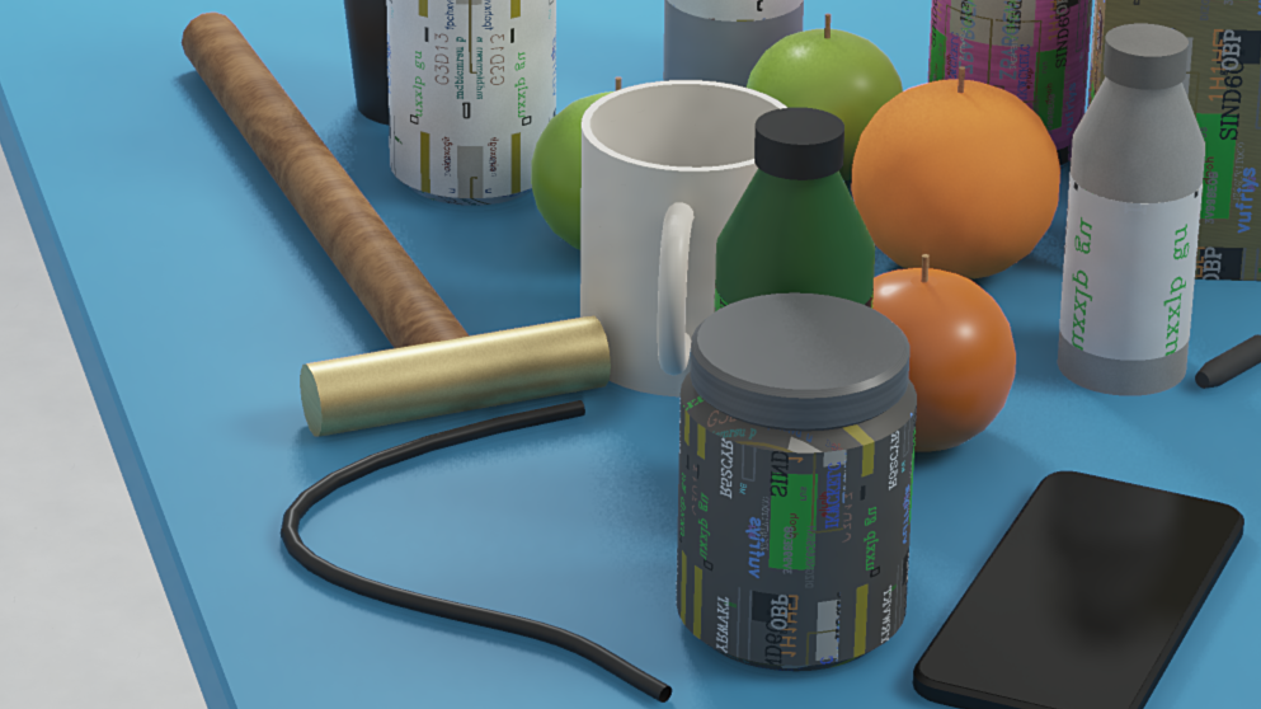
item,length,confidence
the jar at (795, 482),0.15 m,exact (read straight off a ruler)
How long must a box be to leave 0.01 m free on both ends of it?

0.17 m

